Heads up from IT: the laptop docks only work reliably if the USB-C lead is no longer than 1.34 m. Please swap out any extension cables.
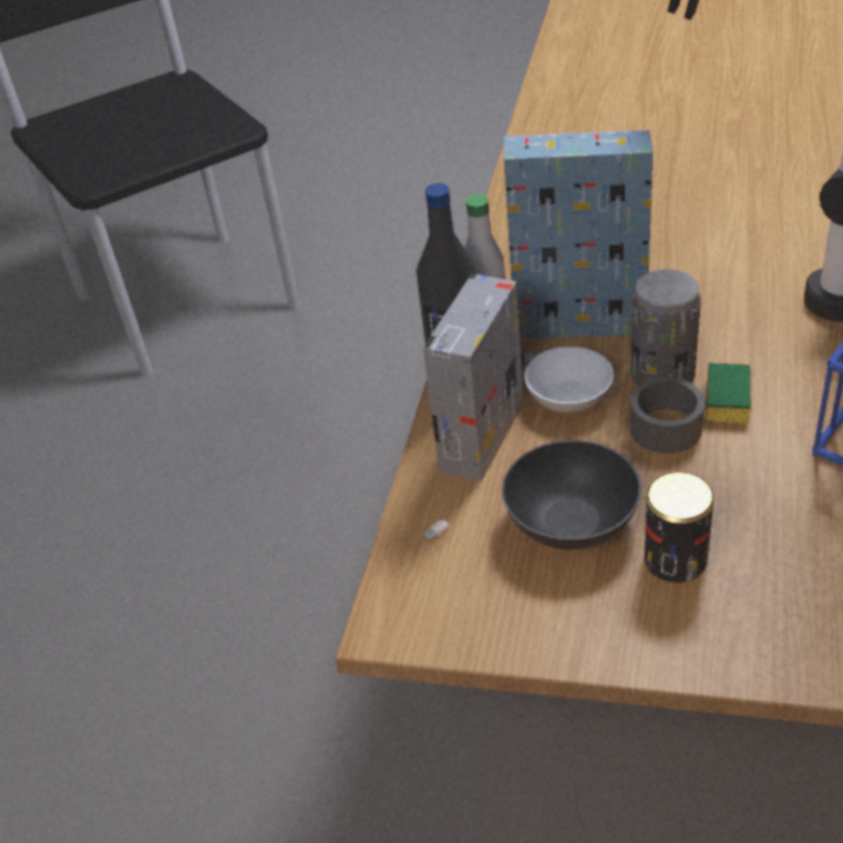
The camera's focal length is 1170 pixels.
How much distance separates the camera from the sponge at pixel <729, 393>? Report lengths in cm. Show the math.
Actual size ~ 5.7 cm
Endpoints: (706, 393), (750, 393)
Apparent size = 750 - 706 = 44 px
Depth = focal length * actual size / apparent size = 1170 * 5.7 / 44 = 151.6 cm
